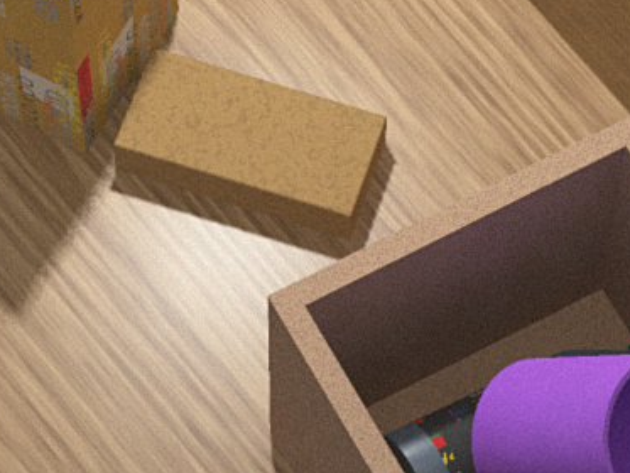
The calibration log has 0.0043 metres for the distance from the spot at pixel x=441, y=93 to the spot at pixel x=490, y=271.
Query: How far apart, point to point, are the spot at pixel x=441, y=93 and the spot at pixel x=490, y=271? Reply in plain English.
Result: I think there's been a mix-up: it looks like 0.2 metres, not 0.0043 metres.
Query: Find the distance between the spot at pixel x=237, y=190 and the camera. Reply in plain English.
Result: Roughly 2.1 metres.
